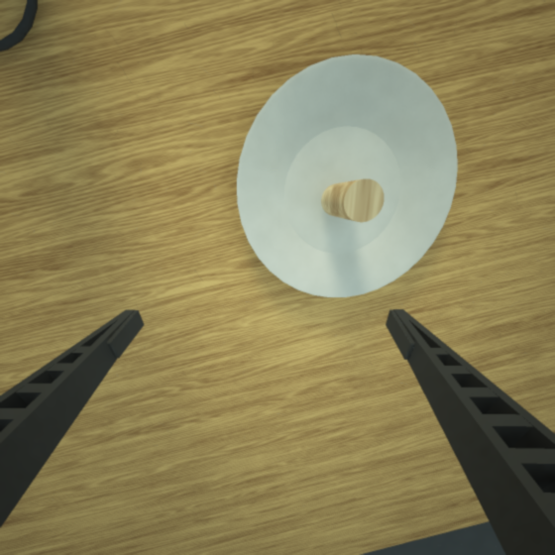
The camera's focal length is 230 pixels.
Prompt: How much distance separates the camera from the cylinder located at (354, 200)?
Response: roughly 7 in

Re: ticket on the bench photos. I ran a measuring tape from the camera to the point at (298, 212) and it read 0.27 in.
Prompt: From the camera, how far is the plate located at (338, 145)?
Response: roughly 8.8 in

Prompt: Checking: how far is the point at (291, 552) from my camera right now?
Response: roughly 17.8 in

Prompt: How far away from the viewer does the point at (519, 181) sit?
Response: roughly 10.1 in

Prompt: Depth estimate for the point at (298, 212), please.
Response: That 0.27 in doesn't fit this picture. I'd estimate 9.5 in.

